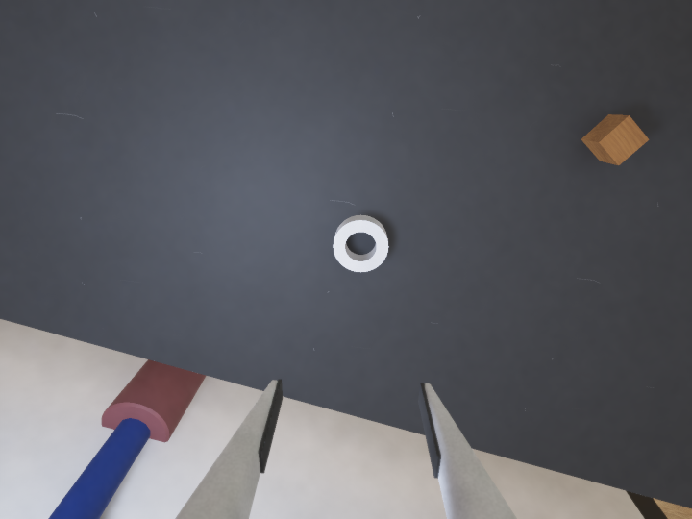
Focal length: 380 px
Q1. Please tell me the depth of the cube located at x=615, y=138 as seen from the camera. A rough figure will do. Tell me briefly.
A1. The camera is 33 centimeters from the cube located at x=615, y=138.

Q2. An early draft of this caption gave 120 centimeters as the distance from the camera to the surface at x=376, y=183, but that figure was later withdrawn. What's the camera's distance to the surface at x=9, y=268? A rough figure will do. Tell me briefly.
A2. The depth is 44 centimeters.

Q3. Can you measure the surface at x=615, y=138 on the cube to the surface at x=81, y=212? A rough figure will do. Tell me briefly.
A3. Looks like 52 centimeters.

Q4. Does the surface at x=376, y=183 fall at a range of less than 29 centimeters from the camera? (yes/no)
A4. no

